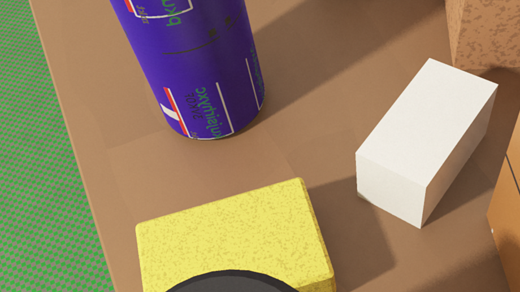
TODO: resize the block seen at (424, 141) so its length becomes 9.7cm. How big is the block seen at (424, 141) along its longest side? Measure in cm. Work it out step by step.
Distance ≈ 30.8 cm
Opposite edges: (377, 205), (468, 73)
Apparent span = sqrt((468 - 377)^2 + (205 - 73)^2) = 160 px
Focal length ≈ 590 px
Physical span = distance * apparent span / focal length = 30.8 * 160 / 590 = 8.4 cm
